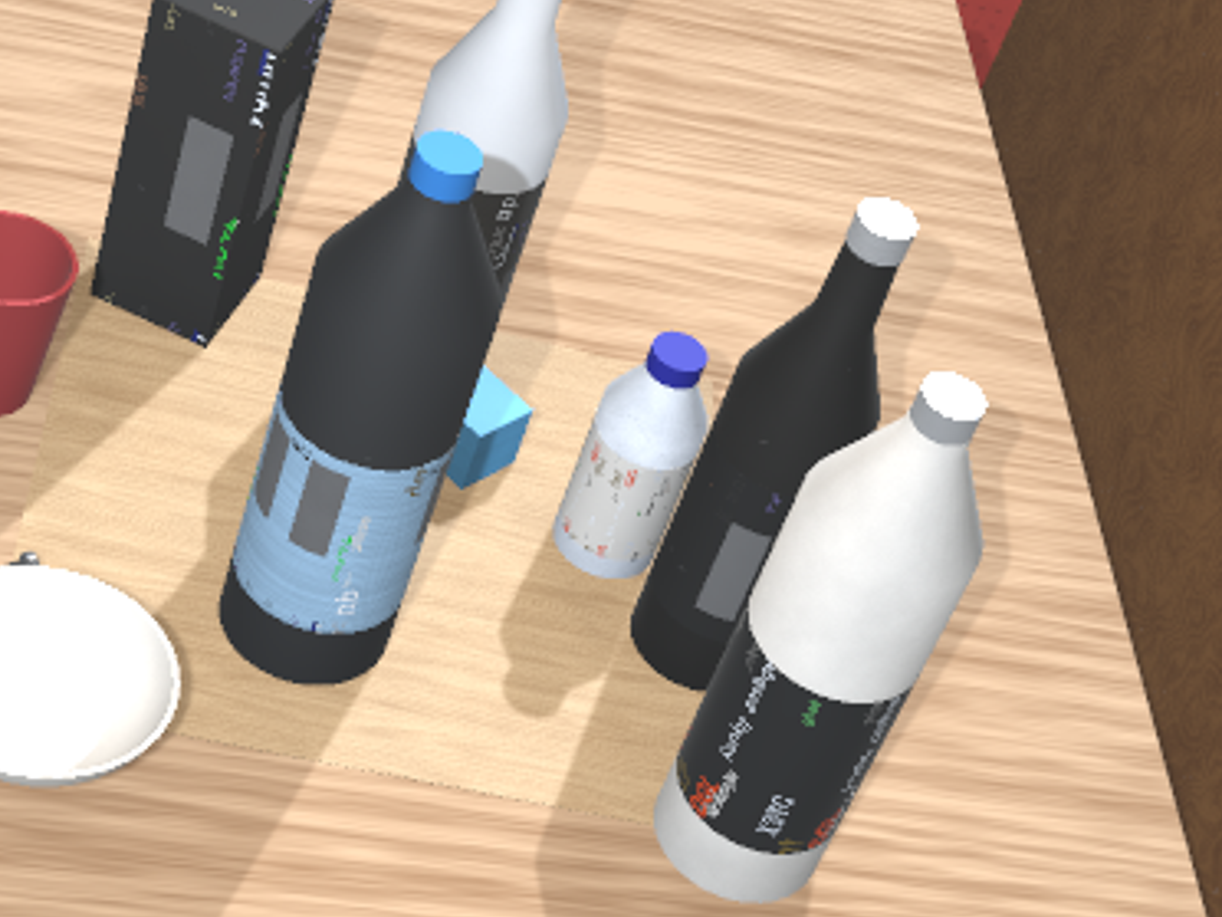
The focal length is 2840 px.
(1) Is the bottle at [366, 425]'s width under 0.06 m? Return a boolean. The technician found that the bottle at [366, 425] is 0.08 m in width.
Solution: False.
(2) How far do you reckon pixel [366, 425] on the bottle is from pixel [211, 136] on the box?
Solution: 0.24 m.
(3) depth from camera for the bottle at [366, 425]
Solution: 1.23 m.
